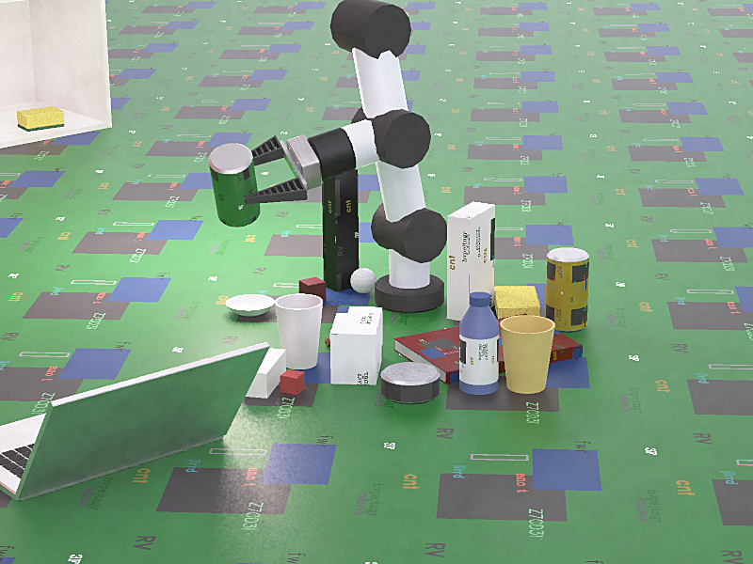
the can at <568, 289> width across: 6 cm
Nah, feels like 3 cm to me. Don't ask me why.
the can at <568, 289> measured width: 6 cm
